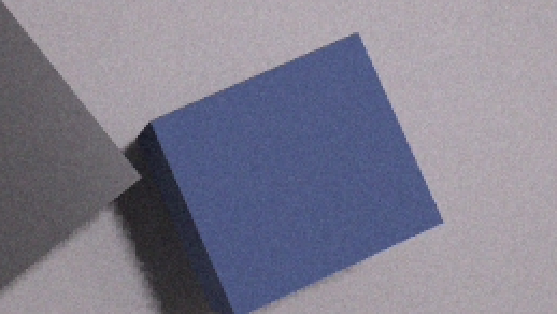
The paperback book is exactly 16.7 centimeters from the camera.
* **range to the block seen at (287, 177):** 18.6 centimeters
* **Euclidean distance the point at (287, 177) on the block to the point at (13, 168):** 4 centimeters
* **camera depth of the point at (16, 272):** 18.1 centimeters
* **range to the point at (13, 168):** 18.2 centimeters
